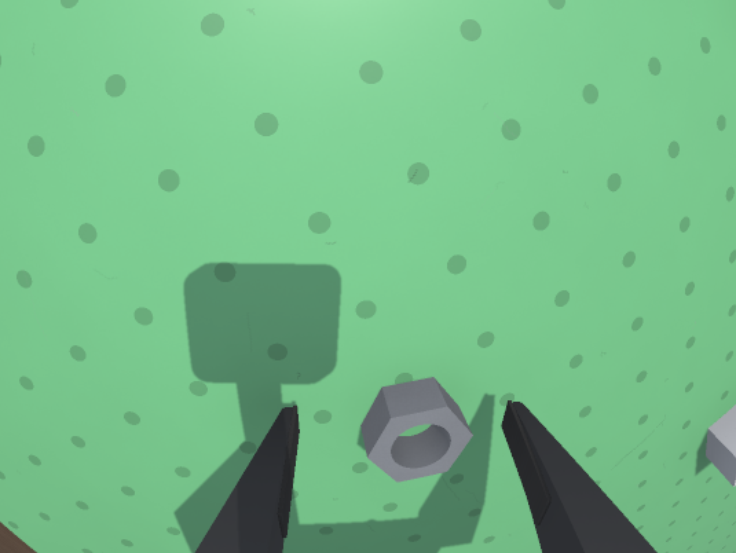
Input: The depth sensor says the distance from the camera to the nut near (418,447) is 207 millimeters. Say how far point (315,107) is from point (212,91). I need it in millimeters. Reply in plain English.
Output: 37 millimeters
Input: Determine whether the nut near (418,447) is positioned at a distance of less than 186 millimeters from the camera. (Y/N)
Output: N.
